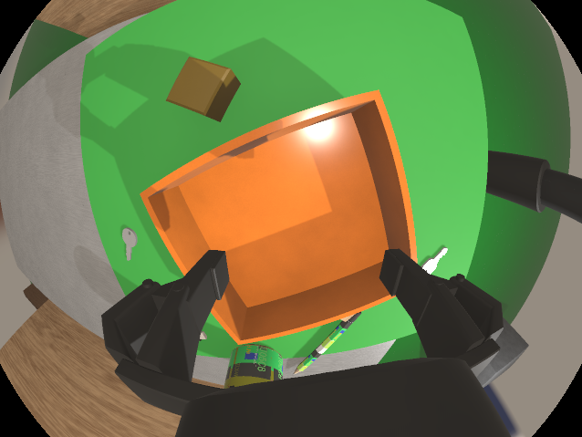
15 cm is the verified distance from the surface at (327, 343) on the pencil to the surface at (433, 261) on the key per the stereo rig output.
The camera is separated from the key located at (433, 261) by 17.6 cm.
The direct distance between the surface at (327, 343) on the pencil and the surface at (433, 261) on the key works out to 15 cm.
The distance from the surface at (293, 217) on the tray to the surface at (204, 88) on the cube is 11.2 cm.
